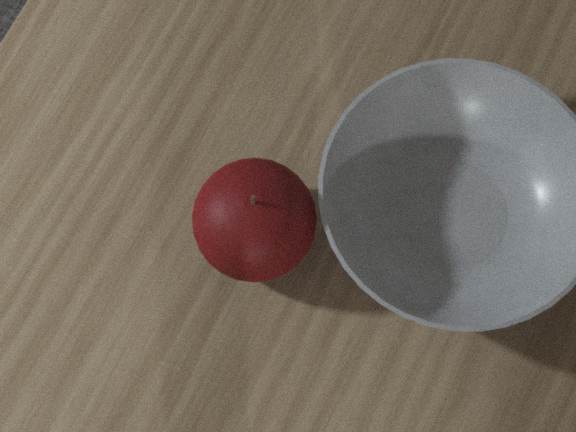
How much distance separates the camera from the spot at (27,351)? Estimated at 30.7 inches.
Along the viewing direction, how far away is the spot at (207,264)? That's 31.4 inches.
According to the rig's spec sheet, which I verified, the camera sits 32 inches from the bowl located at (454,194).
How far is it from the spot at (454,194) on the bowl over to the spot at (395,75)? I get 3.6 inches.
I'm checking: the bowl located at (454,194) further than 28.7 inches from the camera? Yep
